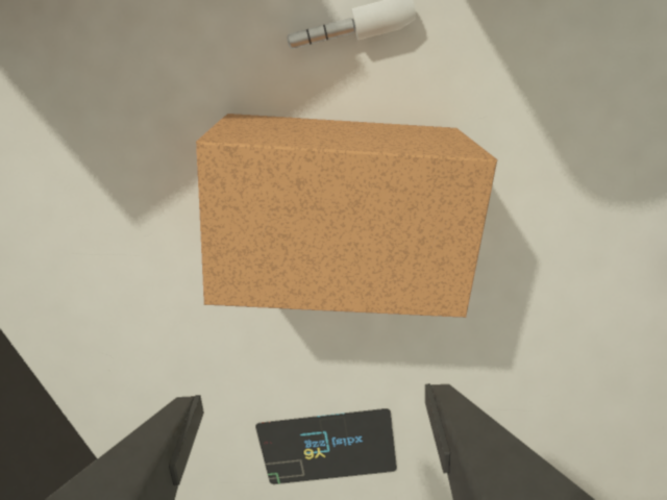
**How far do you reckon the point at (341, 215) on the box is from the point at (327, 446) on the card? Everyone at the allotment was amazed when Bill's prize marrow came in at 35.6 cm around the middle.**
Taking depth into account, the point at (341, 215) on the box and the point at (327, 446) on the card are 19.3 cm apart.

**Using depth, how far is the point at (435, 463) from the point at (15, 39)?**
The distance from the point at (435, 463) to the point at (15, 39) is 33.3 cm.

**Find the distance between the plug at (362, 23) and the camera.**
Seen from the camera, the plug at (362, 23) lies at a depth of 21.2 cm.

